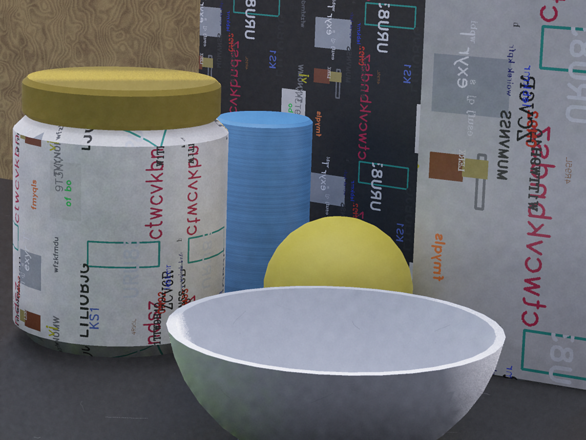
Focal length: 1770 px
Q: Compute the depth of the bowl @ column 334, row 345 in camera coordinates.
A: 61.7 cm
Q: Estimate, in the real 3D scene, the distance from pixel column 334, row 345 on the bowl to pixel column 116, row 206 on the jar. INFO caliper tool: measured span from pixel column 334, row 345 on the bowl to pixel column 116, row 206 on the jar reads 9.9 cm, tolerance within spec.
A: 9.9 cm
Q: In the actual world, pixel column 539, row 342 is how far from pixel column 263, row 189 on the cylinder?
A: 14.5 cm
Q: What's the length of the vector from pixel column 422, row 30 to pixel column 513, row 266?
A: 14.6 cm
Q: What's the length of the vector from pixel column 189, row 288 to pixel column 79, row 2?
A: 63.3 cm
